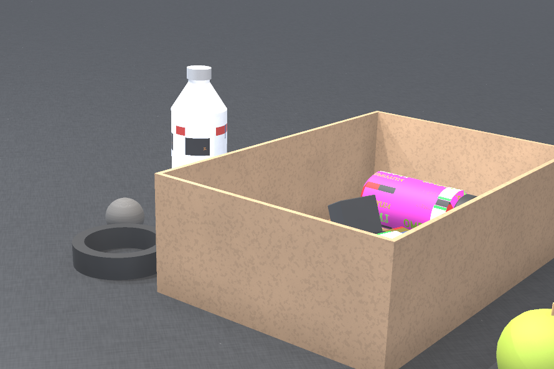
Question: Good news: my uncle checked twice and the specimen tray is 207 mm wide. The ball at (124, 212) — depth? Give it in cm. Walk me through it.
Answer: Real span ≈ 4.0 cm
Opposite edges: (106, 211), (143, 211)
Apparent span = 143 − 106 = 37 px
Focal length ≈ 890 px
Distance = focal length × real span / apparent span = 890 × 4.0 / 37 = 96.2 cm
